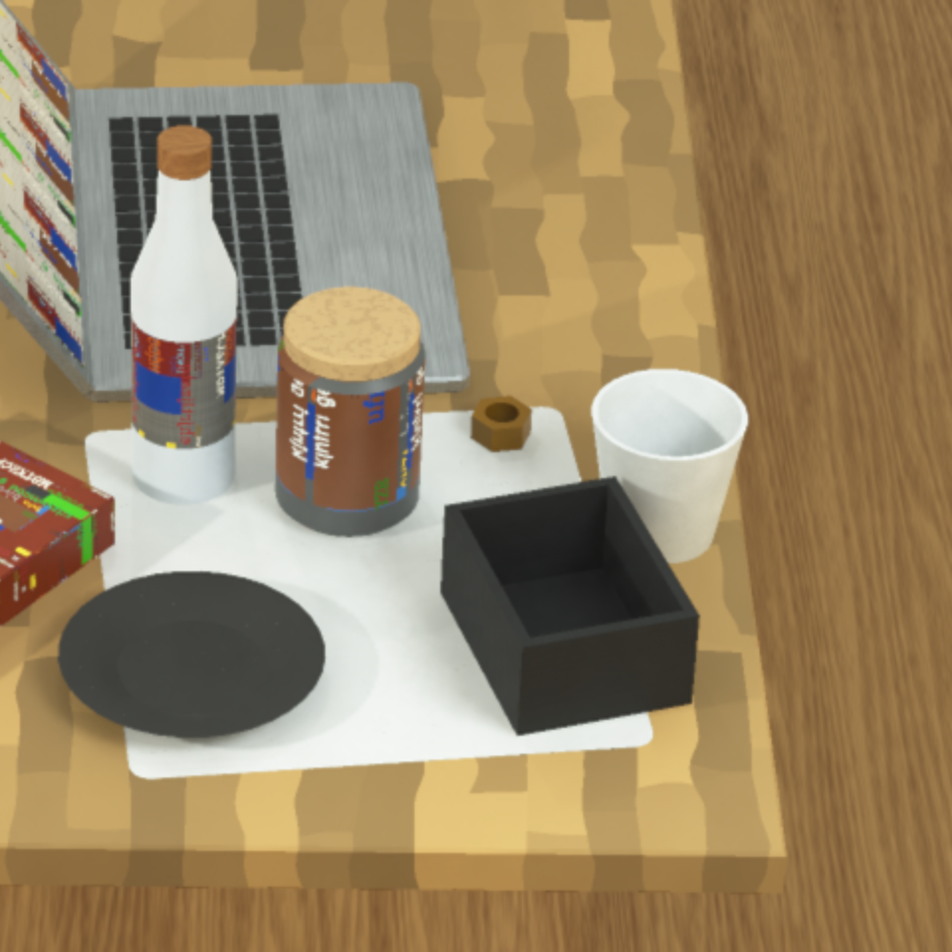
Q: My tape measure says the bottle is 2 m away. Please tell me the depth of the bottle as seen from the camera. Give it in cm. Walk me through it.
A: Depth = 200.0 cm, as given
No estimate is needed, so the answer is 200.0 cm.
